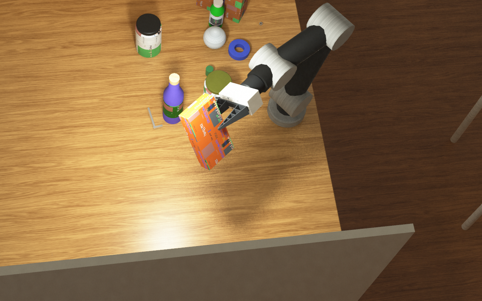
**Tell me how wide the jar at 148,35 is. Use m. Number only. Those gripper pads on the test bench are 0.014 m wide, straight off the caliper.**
0.08

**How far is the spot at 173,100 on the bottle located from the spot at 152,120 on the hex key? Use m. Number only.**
0.15

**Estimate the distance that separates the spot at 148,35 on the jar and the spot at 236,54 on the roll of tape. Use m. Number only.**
0.3

